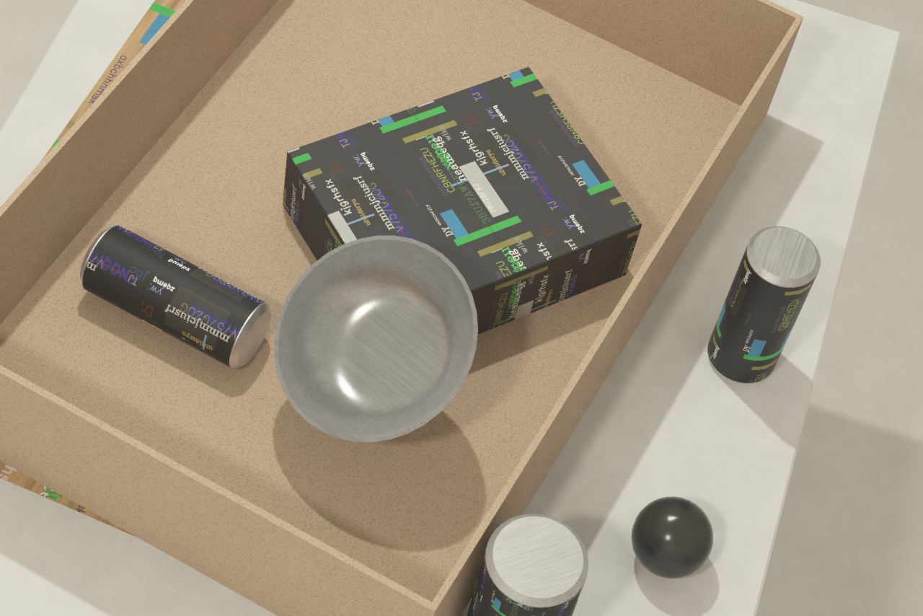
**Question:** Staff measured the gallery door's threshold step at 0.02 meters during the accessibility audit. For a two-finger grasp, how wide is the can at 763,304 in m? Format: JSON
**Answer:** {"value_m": 0.05}

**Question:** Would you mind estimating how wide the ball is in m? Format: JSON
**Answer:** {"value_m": 0.06}

